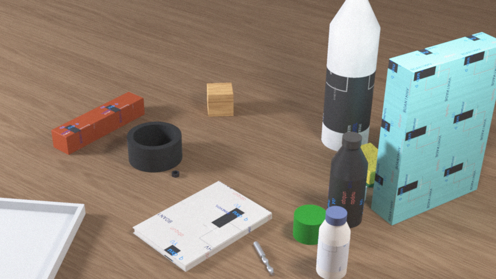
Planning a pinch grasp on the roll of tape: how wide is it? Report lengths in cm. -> 9.5
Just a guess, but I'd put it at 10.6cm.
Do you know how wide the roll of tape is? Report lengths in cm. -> 9.5
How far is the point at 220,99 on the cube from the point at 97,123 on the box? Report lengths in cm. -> 24.4
